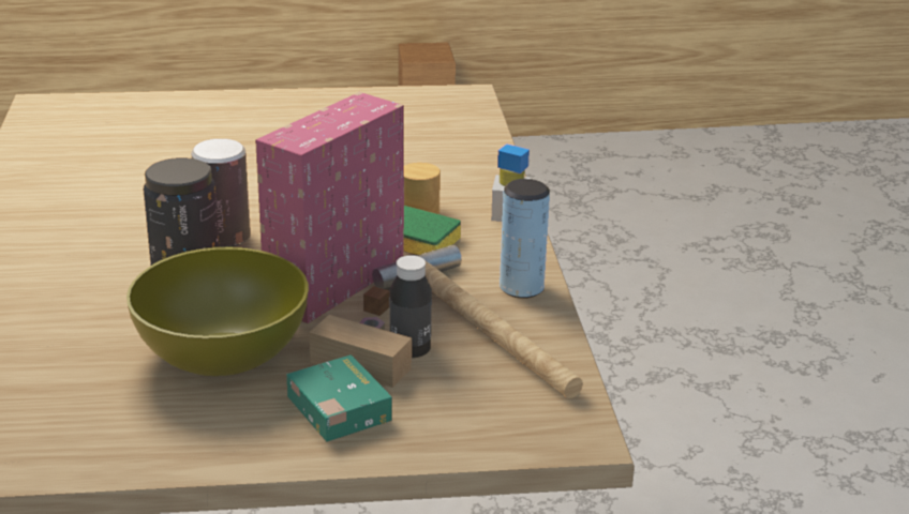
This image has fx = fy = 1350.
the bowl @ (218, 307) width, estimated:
0.19 metres
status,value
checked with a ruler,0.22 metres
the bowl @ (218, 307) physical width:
0.22 metres
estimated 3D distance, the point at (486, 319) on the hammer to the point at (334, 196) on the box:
0.25 metres
